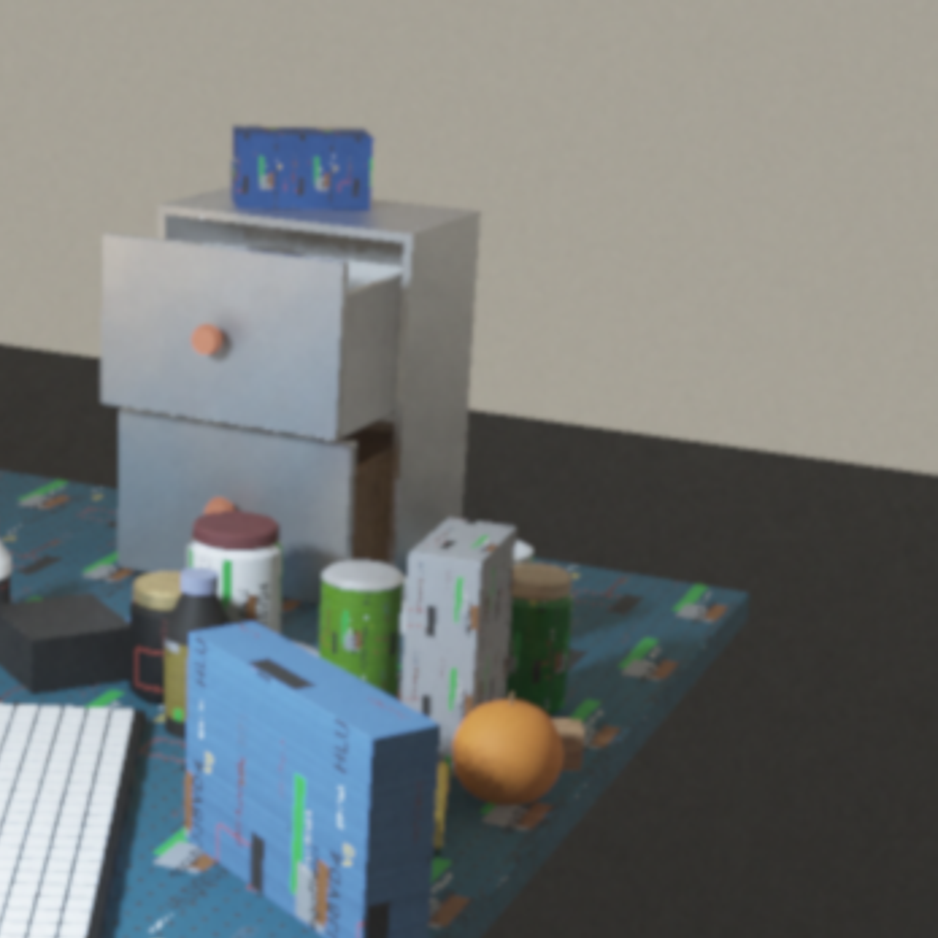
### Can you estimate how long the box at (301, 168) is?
It's 0.4 feet long.

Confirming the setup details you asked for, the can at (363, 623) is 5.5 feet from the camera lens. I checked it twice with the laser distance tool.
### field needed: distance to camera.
It's 5.5 feet away.

